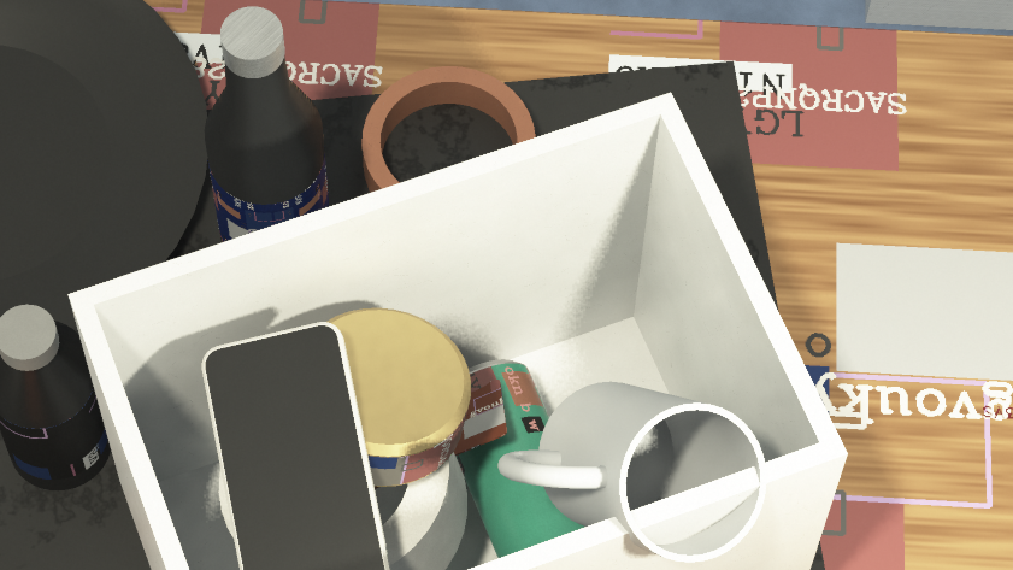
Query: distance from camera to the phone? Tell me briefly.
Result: The camera is separated from the phone by 1.27 m.
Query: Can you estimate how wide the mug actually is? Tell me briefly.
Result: The physical width of the mug comes out to 0.06 m.
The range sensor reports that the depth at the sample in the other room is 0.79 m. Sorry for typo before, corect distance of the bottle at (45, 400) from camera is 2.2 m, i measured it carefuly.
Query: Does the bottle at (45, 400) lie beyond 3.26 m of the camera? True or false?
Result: false
